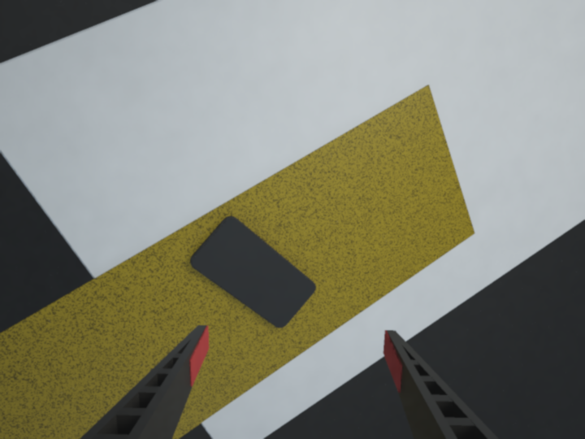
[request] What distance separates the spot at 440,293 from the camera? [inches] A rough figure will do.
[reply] 23 in.
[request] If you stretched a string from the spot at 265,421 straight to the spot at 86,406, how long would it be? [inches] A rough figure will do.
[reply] 9 in.
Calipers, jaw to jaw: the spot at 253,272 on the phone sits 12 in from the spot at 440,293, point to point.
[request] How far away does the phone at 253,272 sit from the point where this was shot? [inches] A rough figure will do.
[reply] 18 in.
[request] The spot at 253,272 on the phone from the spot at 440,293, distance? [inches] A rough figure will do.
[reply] 12 in.
